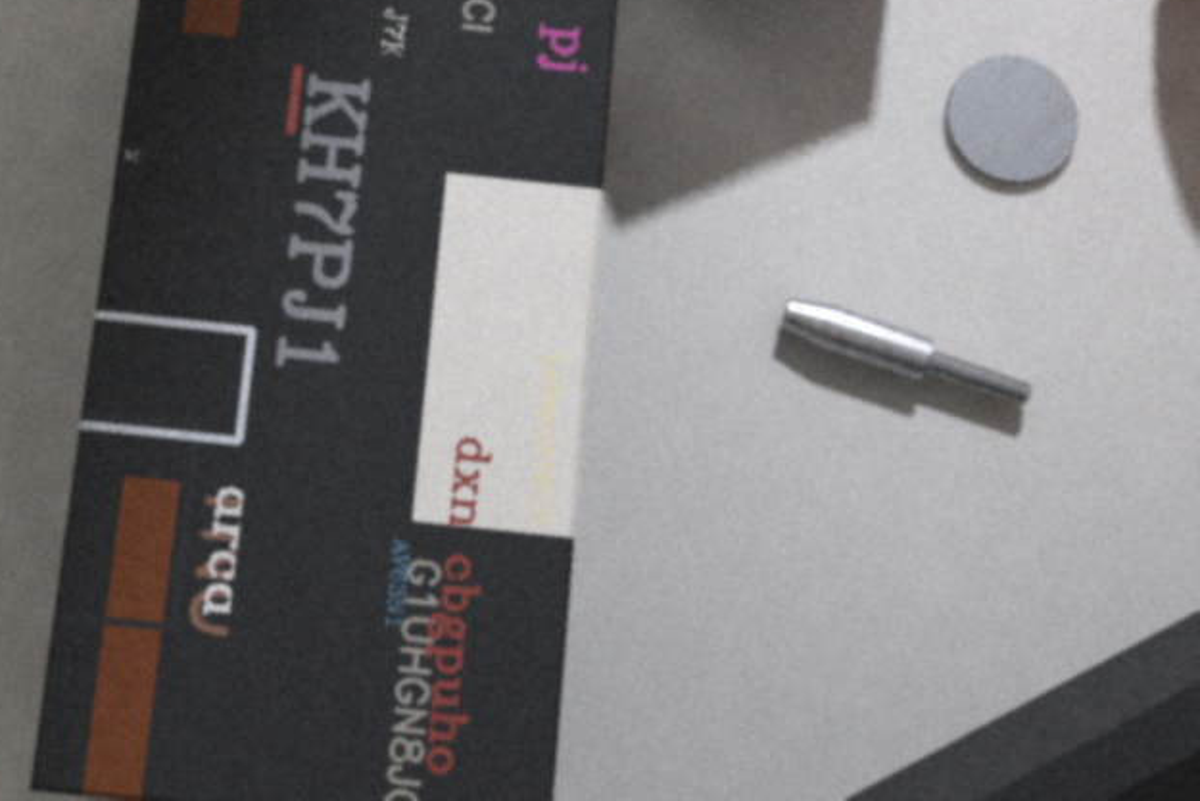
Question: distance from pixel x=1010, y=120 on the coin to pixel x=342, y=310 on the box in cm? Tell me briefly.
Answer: Straight line: 14.6 cm.

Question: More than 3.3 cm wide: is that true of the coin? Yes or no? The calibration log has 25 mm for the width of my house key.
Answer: no

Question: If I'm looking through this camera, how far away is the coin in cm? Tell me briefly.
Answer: I'd say 38.5 cm.

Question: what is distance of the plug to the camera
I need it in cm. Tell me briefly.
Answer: 36.8 cm, roughly.

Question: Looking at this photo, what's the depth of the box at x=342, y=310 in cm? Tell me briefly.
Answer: About 29.3 cm.

